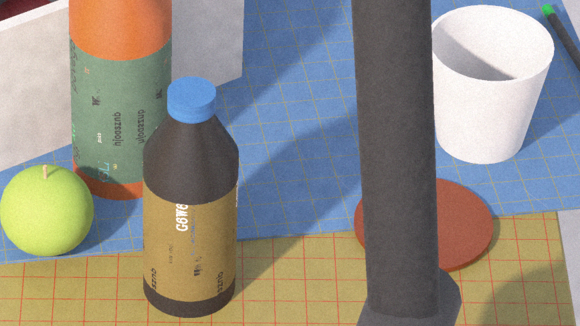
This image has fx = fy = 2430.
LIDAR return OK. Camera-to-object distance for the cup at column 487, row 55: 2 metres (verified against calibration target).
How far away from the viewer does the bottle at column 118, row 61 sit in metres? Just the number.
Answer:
1.84
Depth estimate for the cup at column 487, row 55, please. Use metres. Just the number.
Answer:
2
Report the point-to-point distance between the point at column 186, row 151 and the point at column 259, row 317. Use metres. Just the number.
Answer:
0.17
